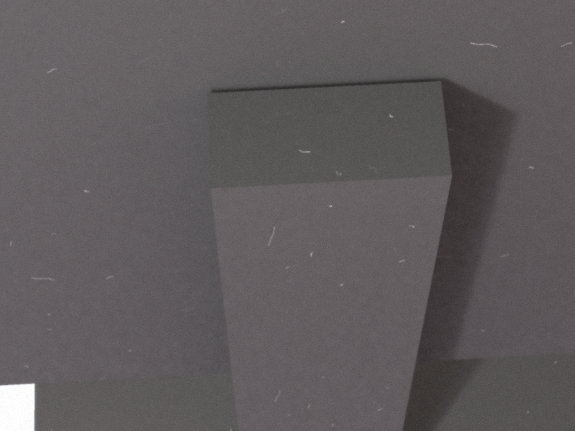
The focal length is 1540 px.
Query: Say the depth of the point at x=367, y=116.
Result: around 36 cm
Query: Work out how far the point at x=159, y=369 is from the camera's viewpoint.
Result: around 53 cm
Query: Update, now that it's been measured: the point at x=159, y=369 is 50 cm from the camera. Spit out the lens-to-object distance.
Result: 50 cm
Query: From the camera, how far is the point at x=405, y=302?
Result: around 39 cm
